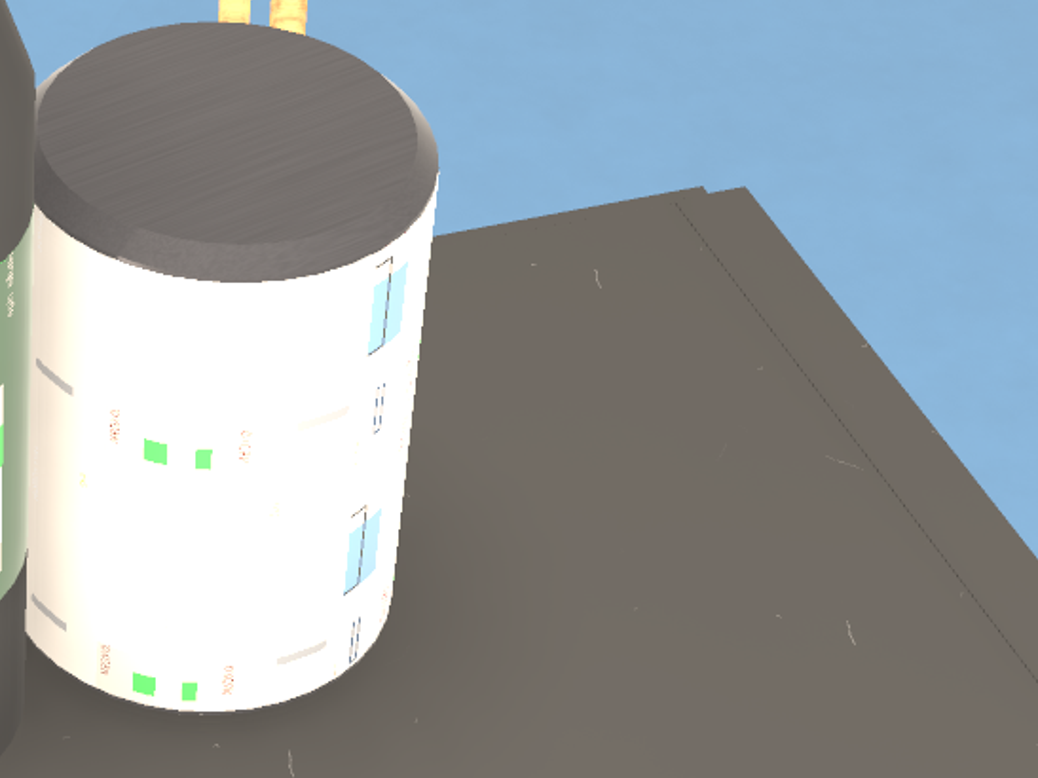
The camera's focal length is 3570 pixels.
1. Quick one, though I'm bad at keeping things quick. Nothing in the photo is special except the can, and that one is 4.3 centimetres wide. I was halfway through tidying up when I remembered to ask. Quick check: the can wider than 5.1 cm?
No
